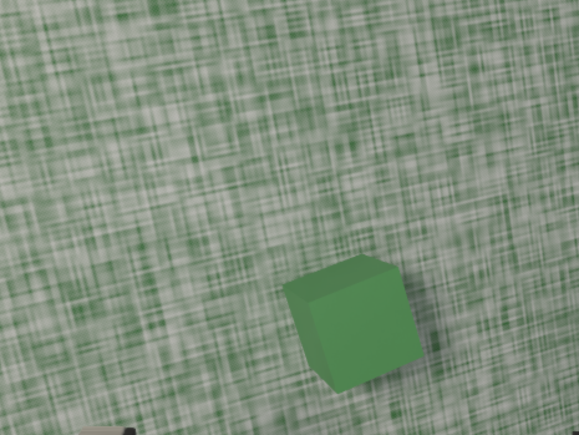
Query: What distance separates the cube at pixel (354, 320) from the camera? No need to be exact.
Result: roughly 20cm
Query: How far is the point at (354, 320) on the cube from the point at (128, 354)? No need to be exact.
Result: roughly 7cm
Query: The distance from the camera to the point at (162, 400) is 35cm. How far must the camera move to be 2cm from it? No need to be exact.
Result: 33cm
